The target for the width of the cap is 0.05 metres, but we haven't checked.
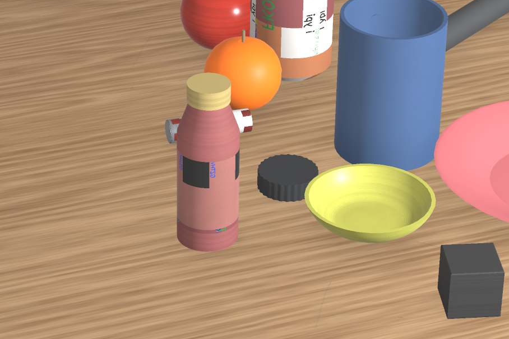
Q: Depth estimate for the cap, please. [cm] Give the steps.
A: True size ≈ 4.1 cm
Edge pixels: (257, 177), (313, 177)
Size in the image = 313 - 257 = 56 px
Focal length ≈ 1960 px
Distance = focal length · true size / size in the image = 1960 · 4.1 / 56 = 143.5 cm
